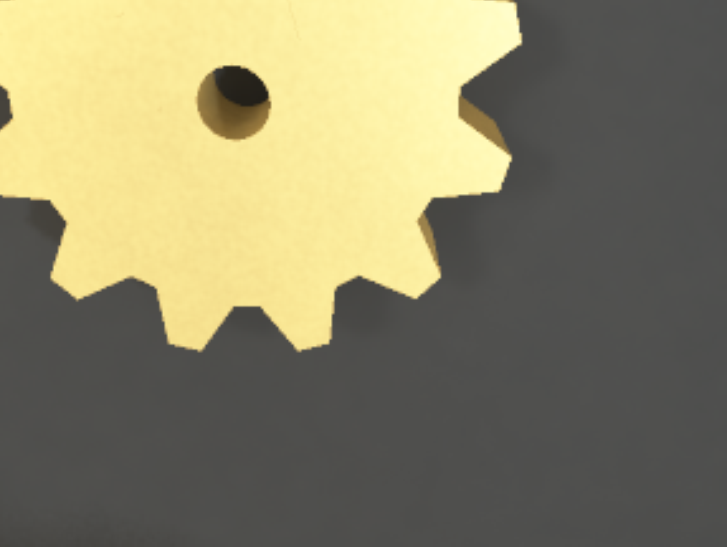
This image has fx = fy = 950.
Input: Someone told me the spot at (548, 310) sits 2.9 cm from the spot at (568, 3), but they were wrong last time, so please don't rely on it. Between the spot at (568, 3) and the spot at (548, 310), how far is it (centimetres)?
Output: Estimated: 3.3 cm.
